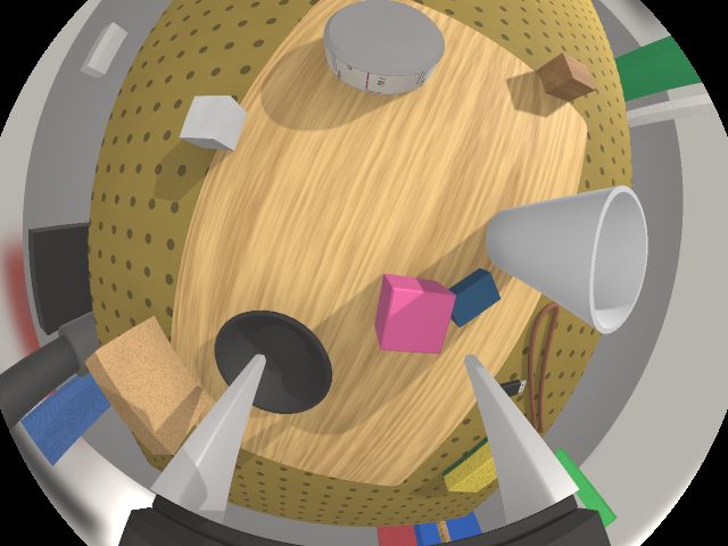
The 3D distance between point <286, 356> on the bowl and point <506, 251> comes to 180 millimetres.
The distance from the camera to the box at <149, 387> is 128 millimetres.
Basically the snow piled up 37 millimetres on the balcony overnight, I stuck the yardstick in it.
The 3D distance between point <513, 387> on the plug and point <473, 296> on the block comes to 131 millimetres.
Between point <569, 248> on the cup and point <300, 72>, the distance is 208 millimetres.
